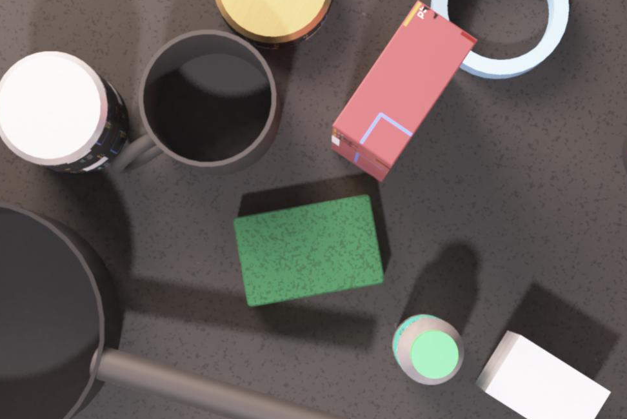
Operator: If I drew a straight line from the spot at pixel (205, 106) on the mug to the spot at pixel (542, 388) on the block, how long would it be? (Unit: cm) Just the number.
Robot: 31
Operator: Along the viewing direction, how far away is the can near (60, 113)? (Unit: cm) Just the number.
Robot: 91.8
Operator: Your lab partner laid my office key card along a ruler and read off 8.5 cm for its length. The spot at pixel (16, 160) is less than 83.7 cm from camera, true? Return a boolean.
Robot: False
